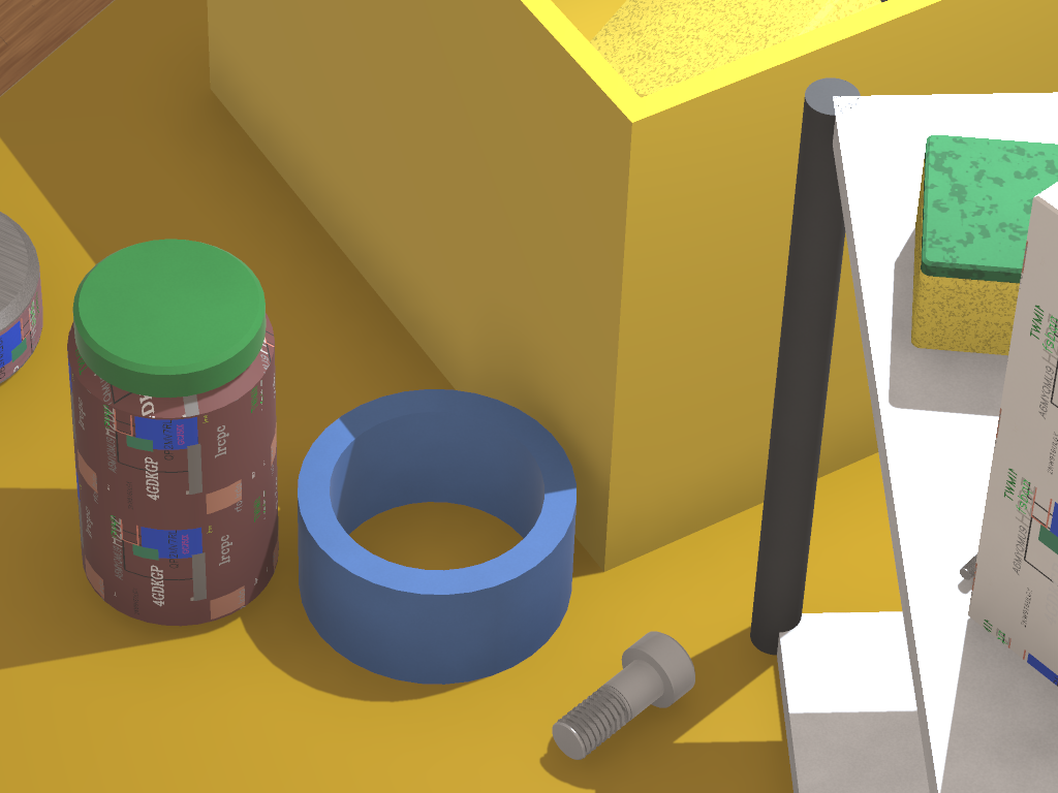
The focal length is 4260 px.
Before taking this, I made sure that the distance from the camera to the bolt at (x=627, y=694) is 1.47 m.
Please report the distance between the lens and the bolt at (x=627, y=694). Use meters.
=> 1.47 m.
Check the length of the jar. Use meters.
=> 0.14 m.
